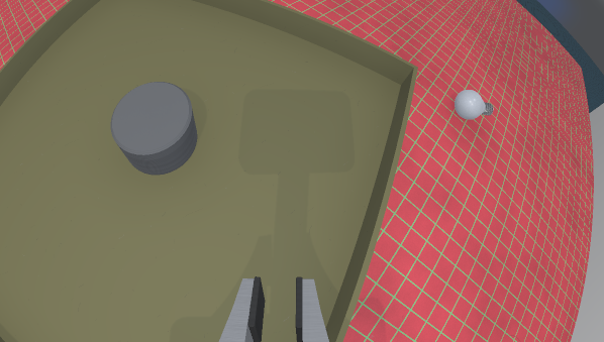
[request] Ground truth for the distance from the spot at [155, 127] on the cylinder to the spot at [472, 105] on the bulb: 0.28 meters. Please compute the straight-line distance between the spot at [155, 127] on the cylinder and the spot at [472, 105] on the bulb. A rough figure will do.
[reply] 0.28 meters
